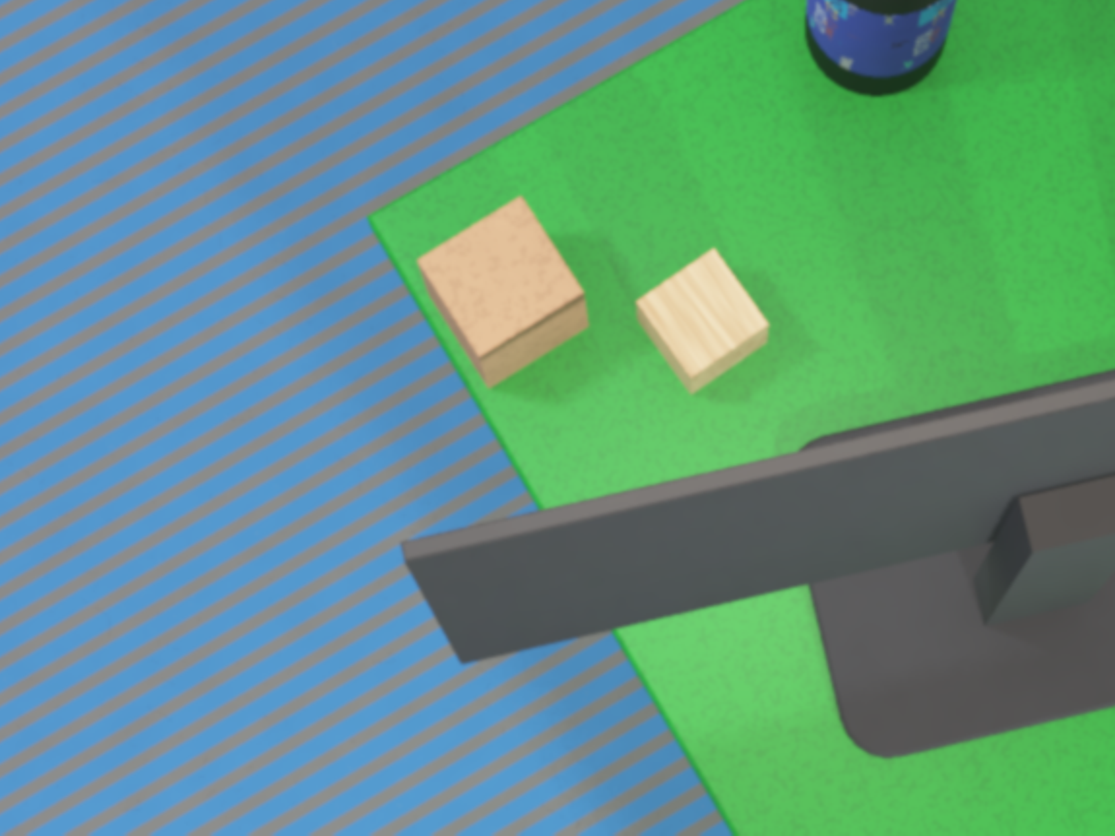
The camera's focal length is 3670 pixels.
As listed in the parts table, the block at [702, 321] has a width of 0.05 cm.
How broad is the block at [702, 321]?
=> I think there's been a mix-up: it looks like 0.05 m, not 0.05 cm.
